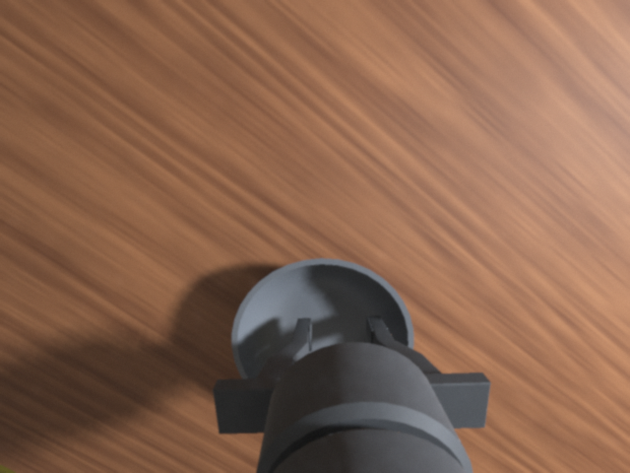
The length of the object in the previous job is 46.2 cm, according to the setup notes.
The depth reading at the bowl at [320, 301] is 16.5 cm.
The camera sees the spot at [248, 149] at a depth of 15 cm.
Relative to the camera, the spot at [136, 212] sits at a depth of 15.7 cm.
